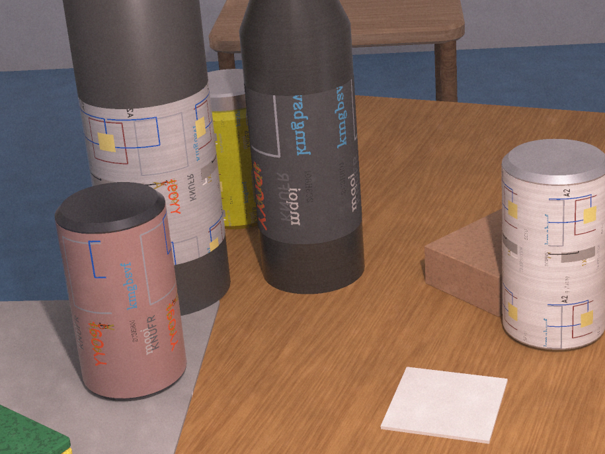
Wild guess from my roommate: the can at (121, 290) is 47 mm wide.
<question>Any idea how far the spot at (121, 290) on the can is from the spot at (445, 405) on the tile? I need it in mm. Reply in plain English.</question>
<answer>Somewhere around 203 mm.</answer>
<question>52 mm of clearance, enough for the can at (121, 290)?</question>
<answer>Nope.</answer>
